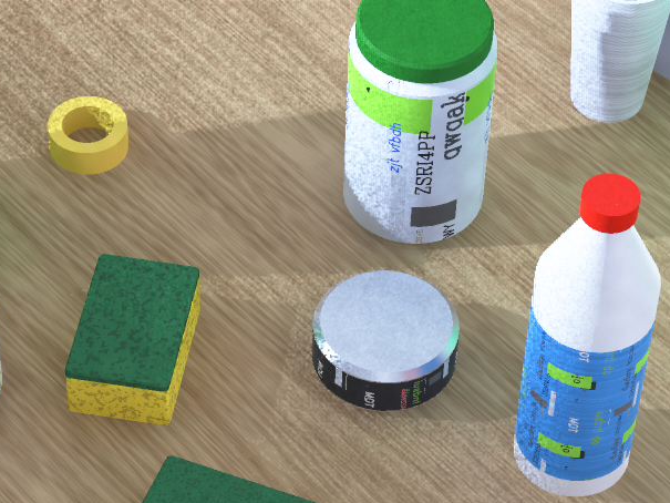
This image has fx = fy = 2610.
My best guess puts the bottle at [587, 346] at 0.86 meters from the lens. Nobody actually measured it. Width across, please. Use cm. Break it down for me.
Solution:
Distance from the camera ≈ 139.3 cm
Edge pixels: (528, 323), (649, 345)
Apparent span = √((649 − 528)² + (345 − 323)²) = 123 px
Actual span = distance from the camera × apparent span / focal length = 139.3 × 123 / 2610 = 6.6 cm
